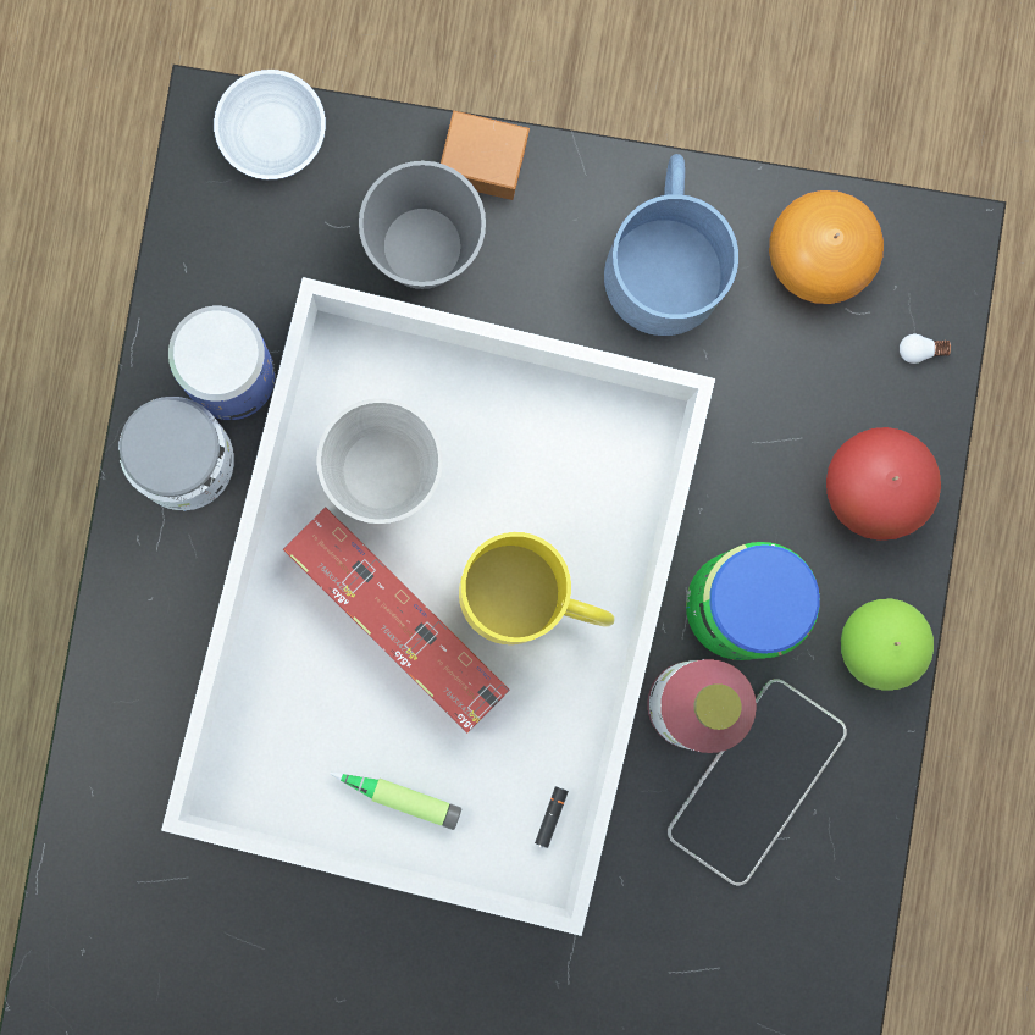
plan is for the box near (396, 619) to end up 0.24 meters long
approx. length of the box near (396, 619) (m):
0.18
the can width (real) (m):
0.06
